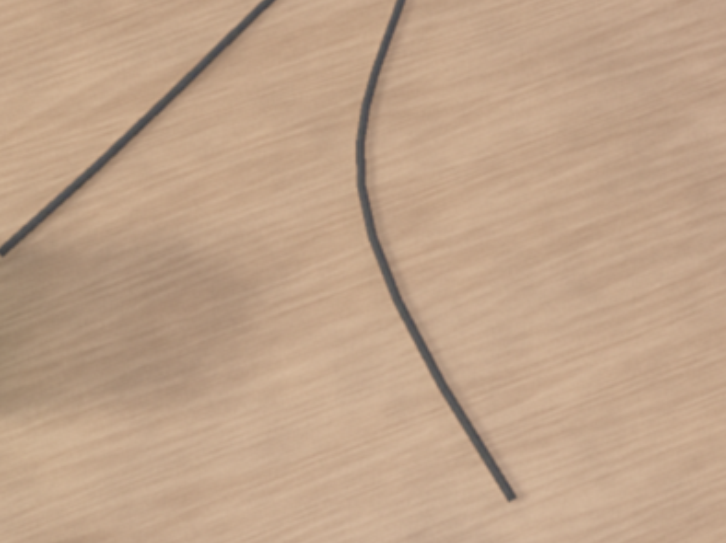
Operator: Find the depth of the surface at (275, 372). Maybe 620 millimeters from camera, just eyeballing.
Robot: 548 millimeters
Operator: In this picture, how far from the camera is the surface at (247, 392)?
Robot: 546 millimeters
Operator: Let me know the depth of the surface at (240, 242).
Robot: 566 millimeters
